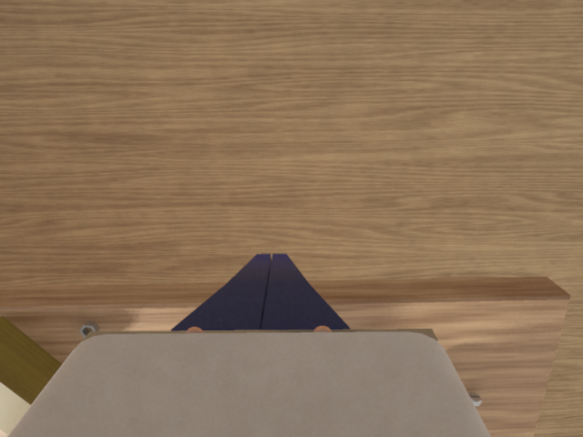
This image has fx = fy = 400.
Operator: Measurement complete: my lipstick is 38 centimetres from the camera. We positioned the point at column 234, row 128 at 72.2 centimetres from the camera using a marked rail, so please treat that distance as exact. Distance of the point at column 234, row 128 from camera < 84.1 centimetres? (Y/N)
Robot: Y
